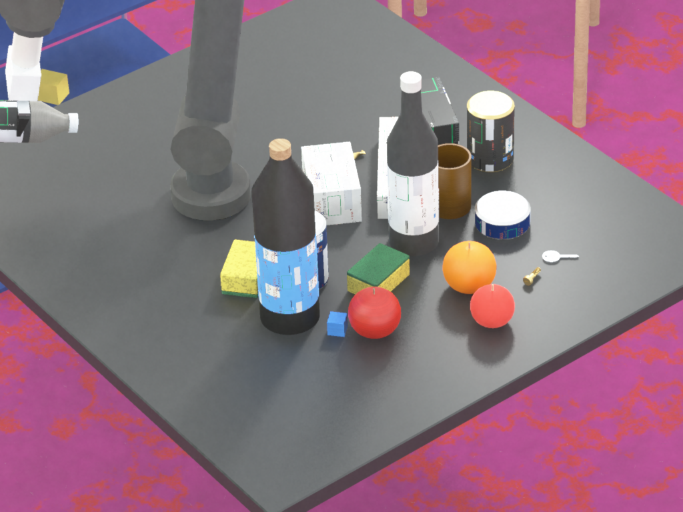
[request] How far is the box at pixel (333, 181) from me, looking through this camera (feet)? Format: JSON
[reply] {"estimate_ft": 12.8}
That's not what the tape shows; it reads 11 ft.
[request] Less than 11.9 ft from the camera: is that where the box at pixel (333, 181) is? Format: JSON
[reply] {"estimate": true}
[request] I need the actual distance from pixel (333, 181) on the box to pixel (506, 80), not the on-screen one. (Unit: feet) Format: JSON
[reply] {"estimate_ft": 4.5}
